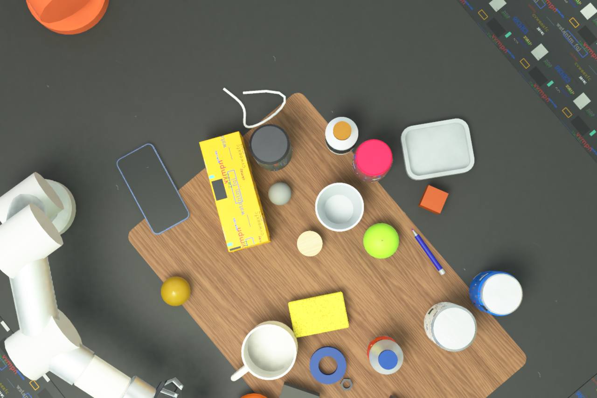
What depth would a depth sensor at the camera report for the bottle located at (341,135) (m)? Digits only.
1.52
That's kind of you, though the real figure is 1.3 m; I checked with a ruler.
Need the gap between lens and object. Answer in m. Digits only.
1.3
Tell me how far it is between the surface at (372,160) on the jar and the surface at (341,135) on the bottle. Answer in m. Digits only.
0.05
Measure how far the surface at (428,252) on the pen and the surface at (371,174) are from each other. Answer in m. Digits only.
0.17
